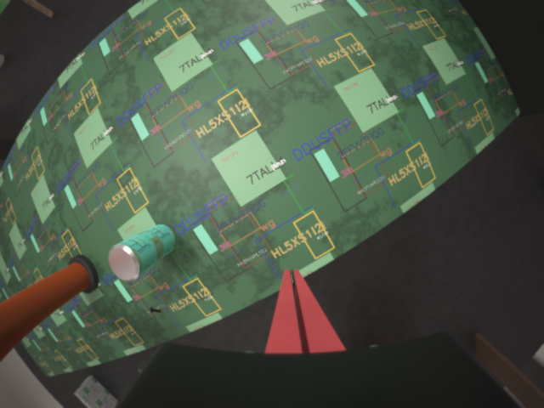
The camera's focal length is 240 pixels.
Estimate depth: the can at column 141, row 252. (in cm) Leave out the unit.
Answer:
27.4
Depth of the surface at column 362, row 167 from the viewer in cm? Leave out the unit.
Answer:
36.9
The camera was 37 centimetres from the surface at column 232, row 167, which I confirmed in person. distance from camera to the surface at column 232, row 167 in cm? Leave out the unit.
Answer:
37
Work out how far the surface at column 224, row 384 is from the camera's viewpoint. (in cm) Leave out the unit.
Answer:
3.7
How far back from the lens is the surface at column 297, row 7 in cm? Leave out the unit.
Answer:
32.8
